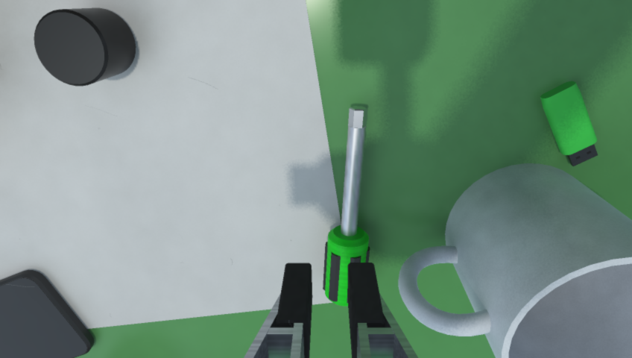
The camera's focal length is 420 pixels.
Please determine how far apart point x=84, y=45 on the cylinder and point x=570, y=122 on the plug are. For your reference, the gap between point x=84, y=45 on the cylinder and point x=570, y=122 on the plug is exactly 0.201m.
0.201m
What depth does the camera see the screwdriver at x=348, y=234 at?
roughly 0.2m
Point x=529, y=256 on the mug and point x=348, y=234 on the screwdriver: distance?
roughly 0.08m
